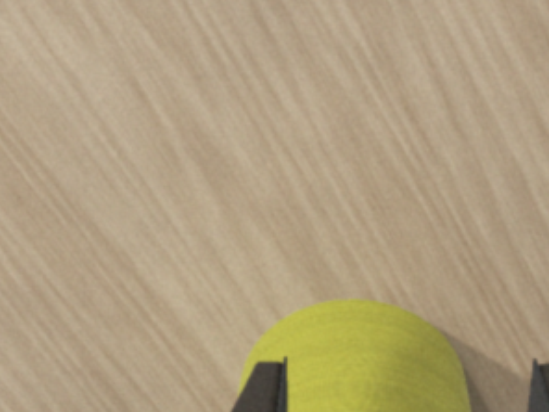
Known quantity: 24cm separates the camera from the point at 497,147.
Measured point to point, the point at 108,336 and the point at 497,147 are 12.5cm apart.
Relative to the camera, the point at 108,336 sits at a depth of 27.6cm.
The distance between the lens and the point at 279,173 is 24.8cm.
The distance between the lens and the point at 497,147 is 24cm.
